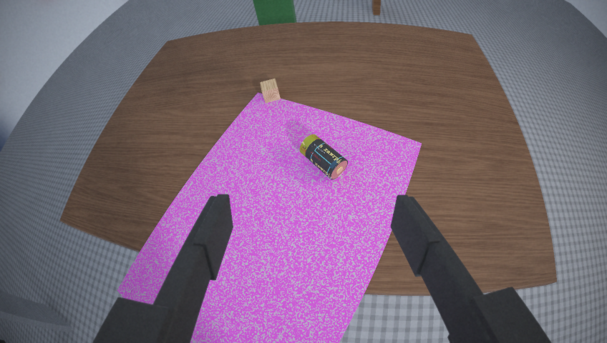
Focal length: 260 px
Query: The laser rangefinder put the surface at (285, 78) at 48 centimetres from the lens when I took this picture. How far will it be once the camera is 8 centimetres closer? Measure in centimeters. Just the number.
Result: 40
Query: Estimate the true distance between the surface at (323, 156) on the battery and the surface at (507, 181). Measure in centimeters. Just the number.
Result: 29
